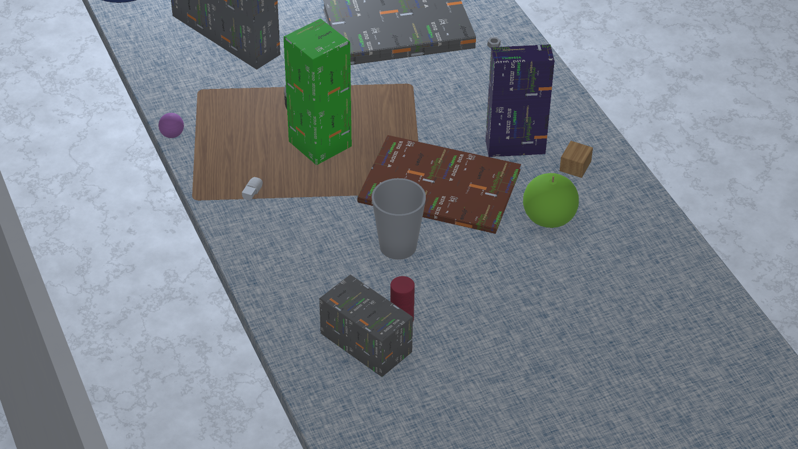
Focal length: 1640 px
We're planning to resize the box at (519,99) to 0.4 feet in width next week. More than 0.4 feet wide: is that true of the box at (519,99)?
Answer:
No.
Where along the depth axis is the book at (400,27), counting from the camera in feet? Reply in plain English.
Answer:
Seen from the camera, the book at (400,27) lies at a depth of 9 feet.
